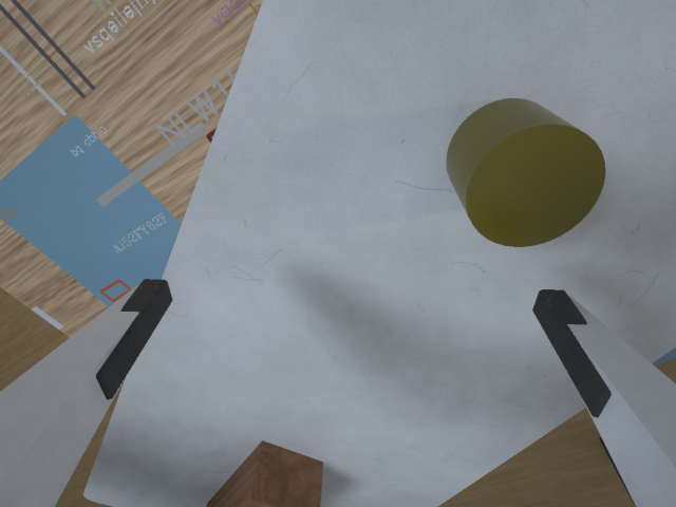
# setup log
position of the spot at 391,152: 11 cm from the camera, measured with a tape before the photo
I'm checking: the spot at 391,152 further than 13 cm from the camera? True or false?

False.

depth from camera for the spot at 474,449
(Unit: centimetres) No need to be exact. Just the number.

19

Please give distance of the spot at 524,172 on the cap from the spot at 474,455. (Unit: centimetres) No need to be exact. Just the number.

16

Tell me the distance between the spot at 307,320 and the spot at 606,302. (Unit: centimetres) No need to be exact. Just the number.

10

